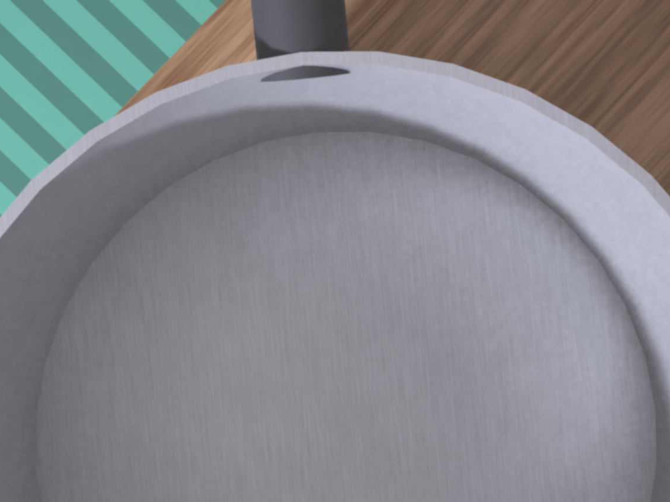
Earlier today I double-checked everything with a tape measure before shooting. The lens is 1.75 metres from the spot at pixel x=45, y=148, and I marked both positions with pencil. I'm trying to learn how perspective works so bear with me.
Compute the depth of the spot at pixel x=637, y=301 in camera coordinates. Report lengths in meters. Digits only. 0.53
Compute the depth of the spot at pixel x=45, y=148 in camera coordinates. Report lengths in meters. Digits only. 1.75
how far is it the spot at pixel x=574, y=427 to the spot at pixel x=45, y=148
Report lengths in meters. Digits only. 1.29
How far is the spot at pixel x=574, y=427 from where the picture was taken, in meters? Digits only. 0.55
